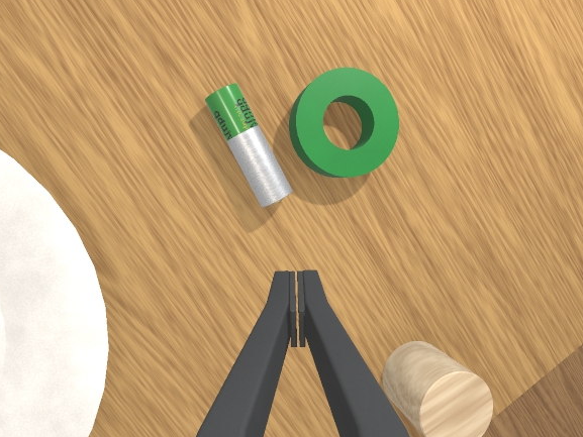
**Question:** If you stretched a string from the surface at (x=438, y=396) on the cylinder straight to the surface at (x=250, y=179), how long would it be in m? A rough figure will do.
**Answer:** 0.16 m

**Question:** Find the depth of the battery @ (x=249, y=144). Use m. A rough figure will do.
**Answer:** 0.23 m

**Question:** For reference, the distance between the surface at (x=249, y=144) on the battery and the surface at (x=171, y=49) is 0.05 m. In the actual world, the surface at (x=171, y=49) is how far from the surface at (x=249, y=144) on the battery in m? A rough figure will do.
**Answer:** 0.05 m

